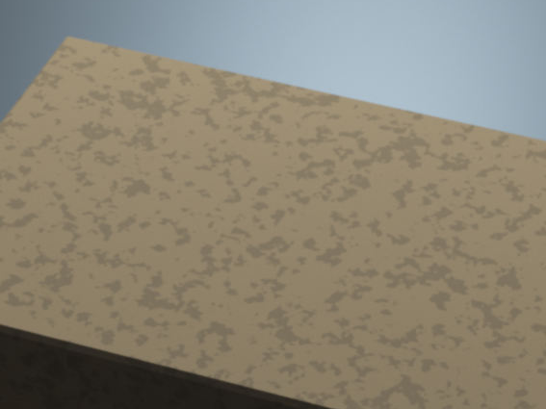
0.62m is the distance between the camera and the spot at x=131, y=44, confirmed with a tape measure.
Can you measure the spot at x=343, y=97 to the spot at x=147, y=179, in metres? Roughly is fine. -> 0.06
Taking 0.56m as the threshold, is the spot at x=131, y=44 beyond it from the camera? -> Yes
